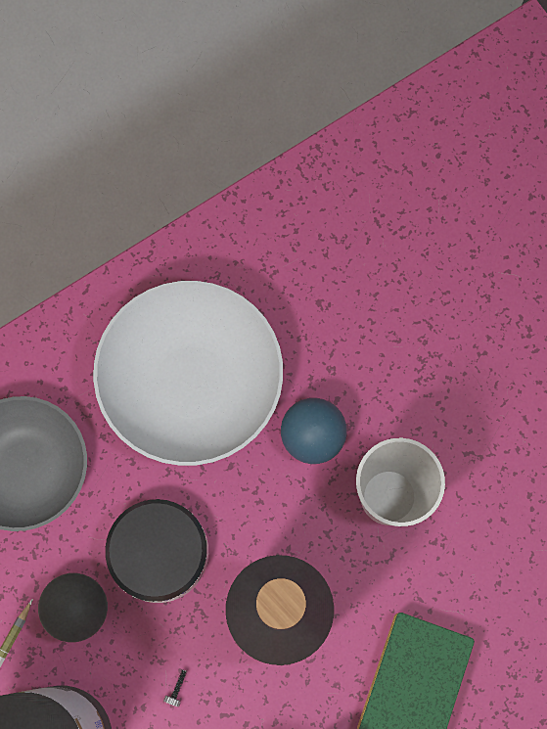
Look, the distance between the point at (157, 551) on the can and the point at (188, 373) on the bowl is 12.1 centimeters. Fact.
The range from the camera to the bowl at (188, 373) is 78.4 centimeters.
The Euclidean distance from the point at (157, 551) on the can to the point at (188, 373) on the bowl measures 12.1 centimeters.
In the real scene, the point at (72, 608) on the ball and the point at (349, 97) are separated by 86.5 centimeters, point to point.
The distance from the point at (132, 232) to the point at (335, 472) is 67.2 centimeters.
